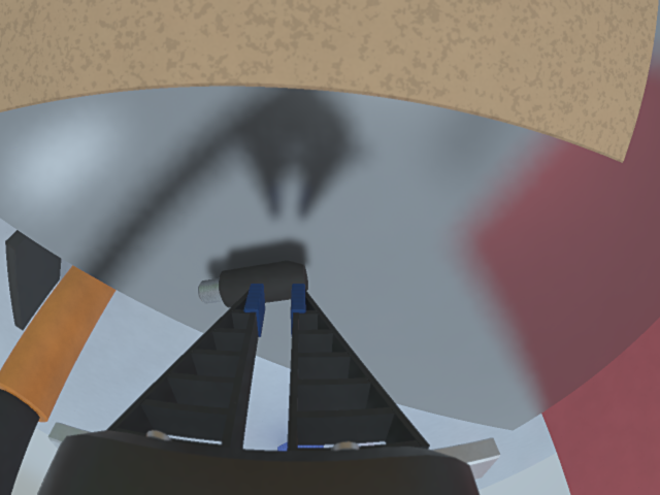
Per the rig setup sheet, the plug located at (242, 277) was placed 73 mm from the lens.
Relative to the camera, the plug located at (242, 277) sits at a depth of 73 mm.
